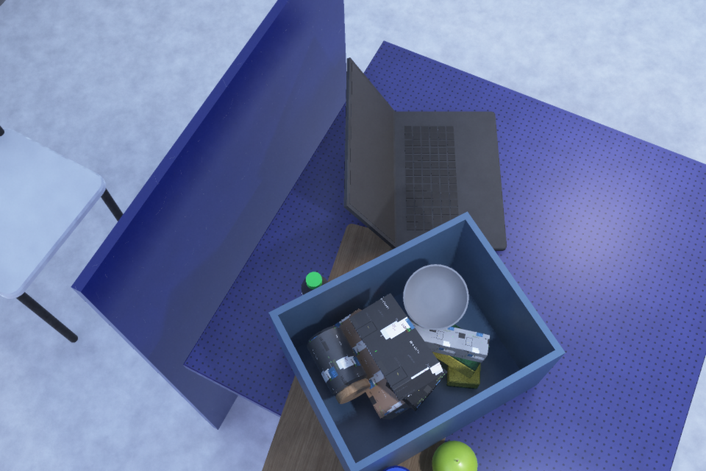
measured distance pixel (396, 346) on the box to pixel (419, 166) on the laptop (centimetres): 52
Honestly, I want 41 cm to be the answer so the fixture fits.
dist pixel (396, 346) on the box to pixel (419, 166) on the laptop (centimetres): 52
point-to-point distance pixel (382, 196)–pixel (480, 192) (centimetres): 23
